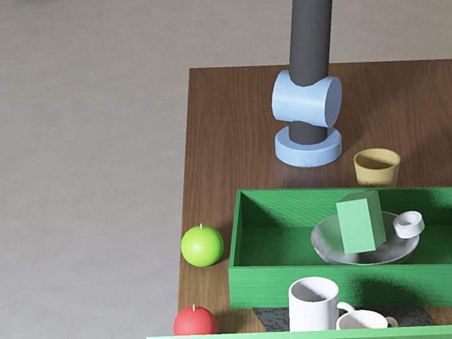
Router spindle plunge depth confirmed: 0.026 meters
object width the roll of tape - 0.05 meters
